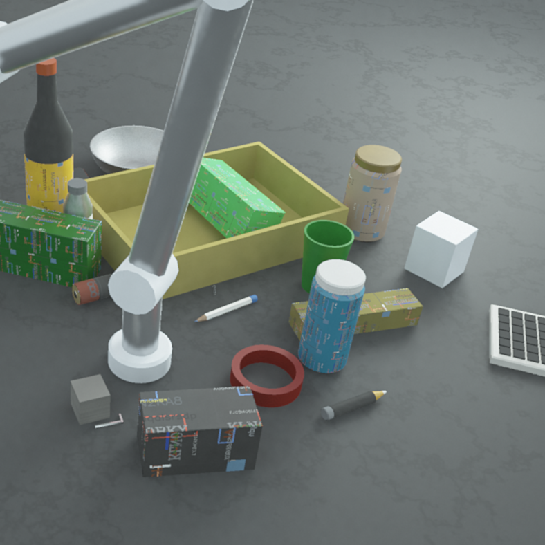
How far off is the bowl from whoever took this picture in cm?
about 159.1 cm
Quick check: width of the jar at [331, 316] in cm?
about 6.6 cm
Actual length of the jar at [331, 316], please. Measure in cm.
about 15.9 cm
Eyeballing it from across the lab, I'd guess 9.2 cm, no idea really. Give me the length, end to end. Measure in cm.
about 15.9 cm
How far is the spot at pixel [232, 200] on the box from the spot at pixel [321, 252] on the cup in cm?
about 19.3 cm
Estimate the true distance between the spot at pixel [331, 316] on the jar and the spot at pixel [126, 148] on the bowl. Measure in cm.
about 67.8 cm
